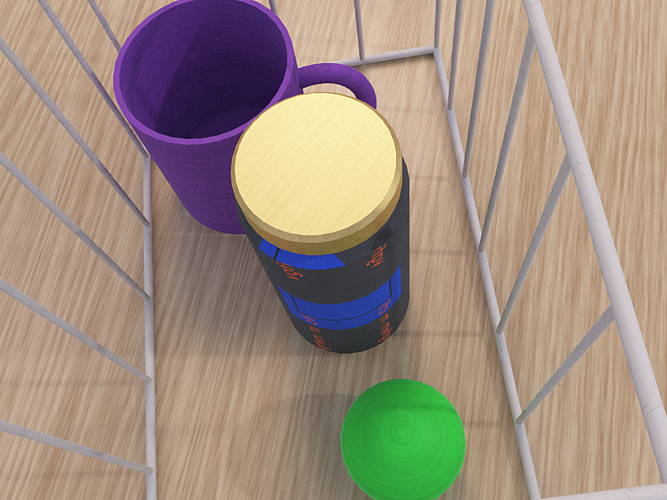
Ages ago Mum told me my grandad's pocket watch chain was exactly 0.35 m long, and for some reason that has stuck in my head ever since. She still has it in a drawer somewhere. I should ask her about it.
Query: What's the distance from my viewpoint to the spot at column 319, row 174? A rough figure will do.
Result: 0.25 m
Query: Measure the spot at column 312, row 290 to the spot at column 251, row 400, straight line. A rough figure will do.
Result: 0.11 m
